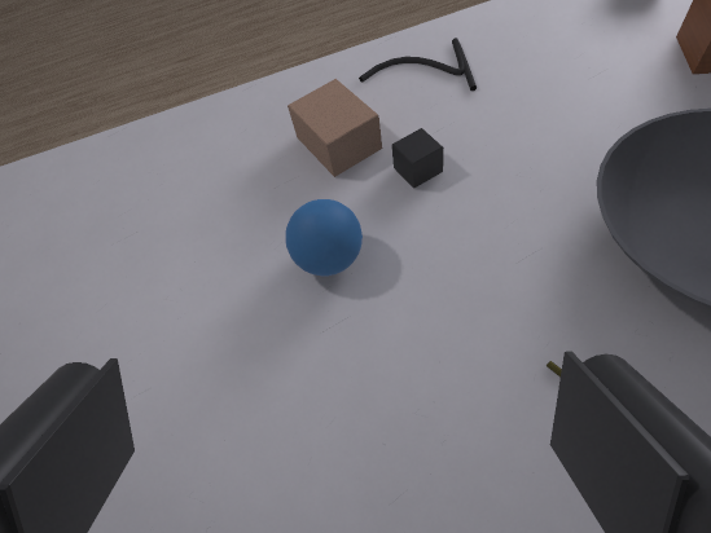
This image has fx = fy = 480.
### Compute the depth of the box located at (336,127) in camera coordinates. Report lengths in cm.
39.9

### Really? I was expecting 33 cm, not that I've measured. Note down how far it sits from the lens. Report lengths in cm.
39.9

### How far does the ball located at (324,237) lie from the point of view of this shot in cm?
32.5

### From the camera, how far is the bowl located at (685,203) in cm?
35.8

